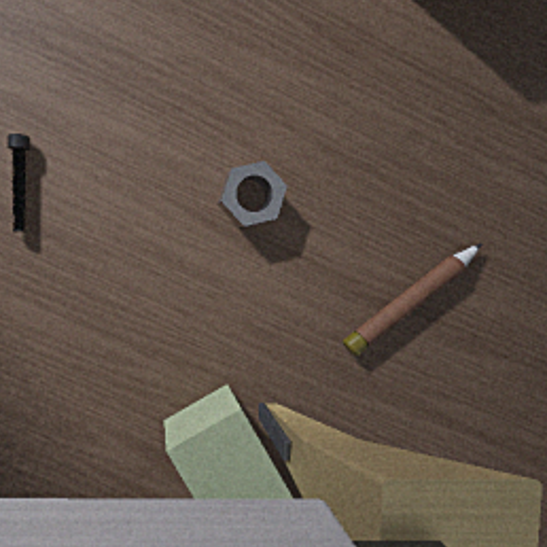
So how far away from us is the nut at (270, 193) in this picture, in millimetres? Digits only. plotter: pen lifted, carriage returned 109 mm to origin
260
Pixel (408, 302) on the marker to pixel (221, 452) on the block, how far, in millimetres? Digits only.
137
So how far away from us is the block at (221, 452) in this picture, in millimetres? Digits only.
228
